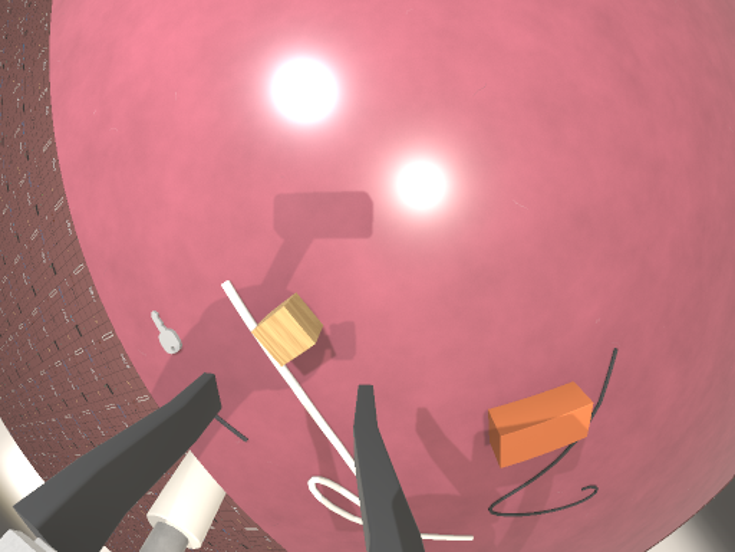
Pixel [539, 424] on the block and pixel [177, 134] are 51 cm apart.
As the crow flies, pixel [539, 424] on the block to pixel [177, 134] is 51 cm.
